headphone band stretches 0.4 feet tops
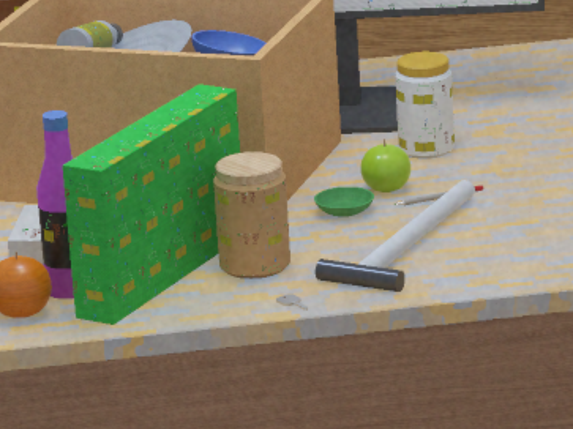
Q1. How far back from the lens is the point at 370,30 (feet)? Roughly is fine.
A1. ~22 feet

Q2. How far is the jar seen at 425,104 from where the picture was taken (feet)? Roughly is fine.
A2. ~14 feet

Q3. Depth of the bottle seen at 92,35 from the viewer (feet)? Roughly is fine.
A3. ~14 feet

